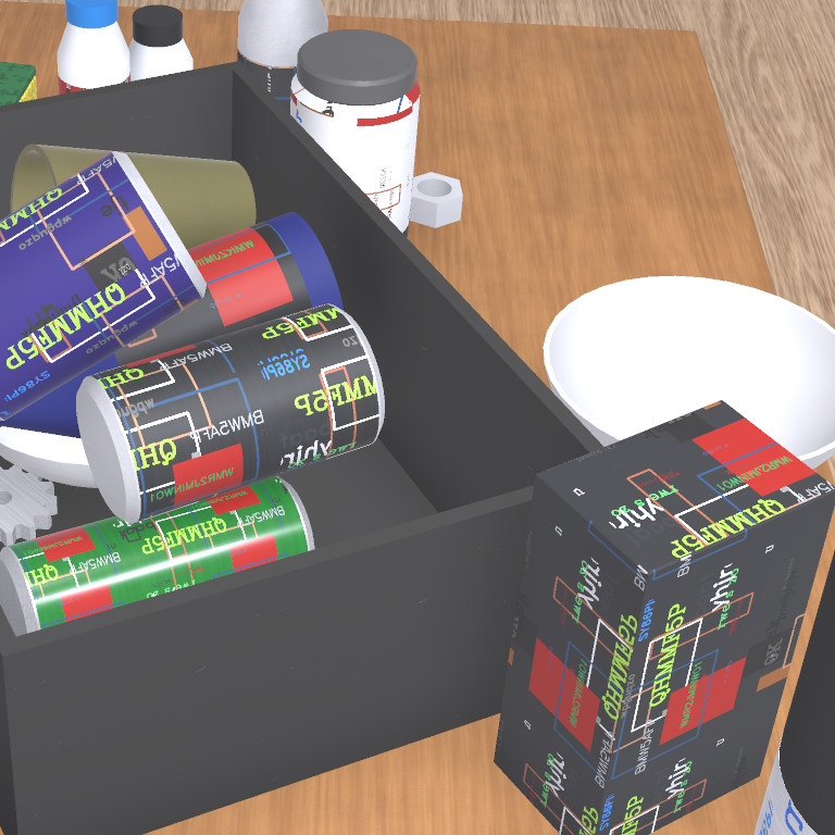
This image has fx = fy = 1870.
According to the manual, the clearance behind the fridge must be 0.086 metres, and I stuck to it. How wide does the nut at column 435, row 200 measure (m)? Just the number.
0.03
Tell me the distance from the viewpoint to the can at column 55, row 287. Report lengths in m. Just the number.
0.771
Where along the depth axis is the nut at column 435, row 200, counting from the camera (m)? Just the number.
1.102
